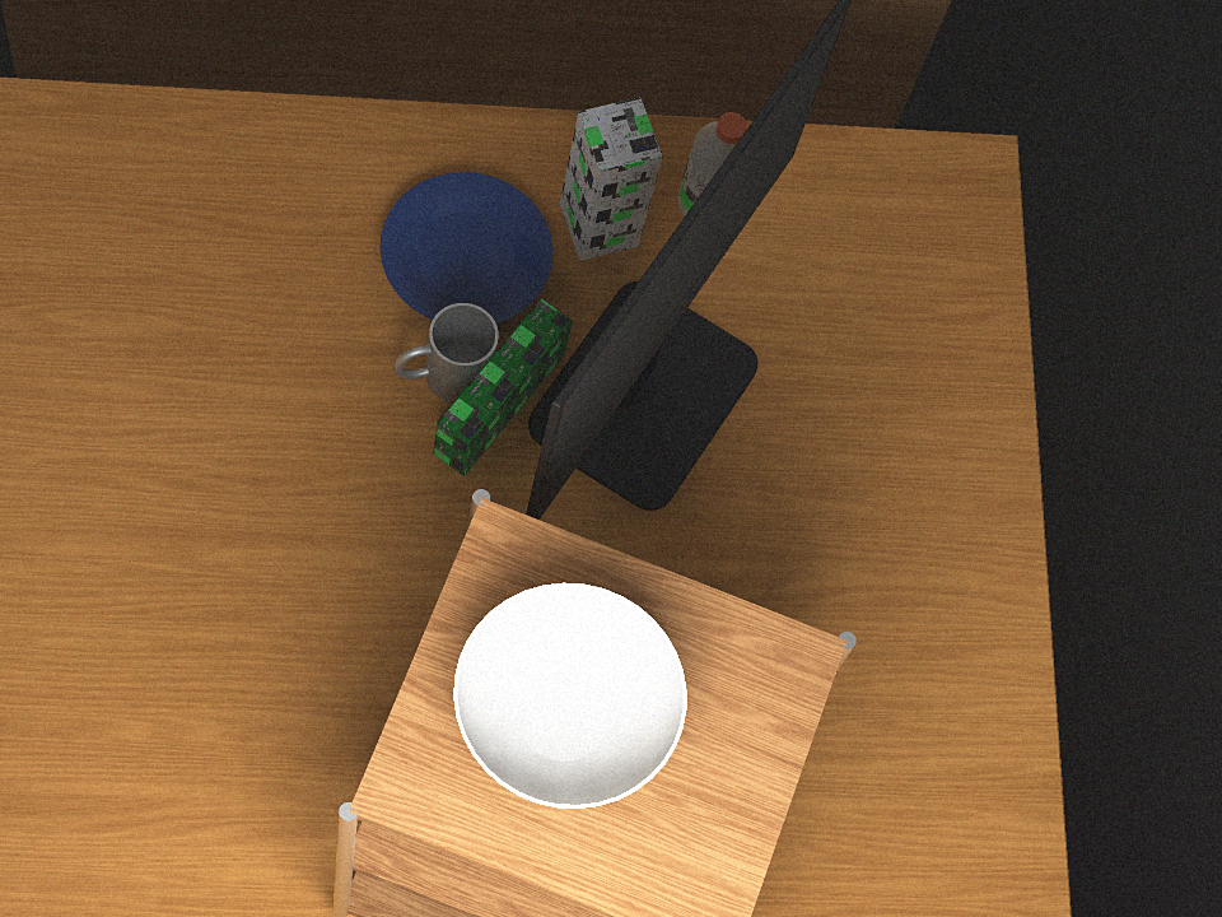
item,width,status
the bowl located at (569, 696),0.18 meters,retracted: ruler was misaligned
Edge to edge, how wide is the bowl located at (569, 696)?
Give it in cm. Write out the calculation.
Depth ≈ 203.6 cm
Edge pixels: (453, 696), (685, 696)
Size in pixels = 685 − 453 = 232 px
Focal length ≈ 2520 px
Real size = depth × size in pixels ÷ focal length = 203.6 × 232 ÷ 2520 = 18.7 cm
